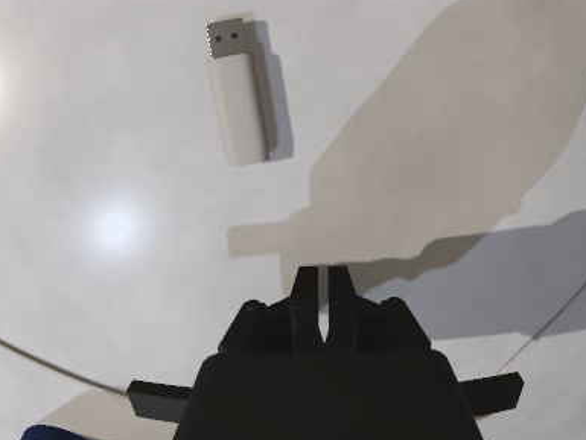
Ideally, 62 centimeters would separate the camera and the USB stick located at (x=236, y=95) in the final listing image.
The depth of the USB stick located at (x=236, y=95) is 11.8 centimeters.
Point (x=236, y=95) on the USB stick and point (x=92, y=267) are 9.1 centimeters apart.
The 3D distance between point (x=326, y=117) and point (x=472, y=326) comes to 12.6 centimeters.
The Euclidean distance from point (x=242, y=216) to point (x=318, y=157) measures 3.5 centimeters.
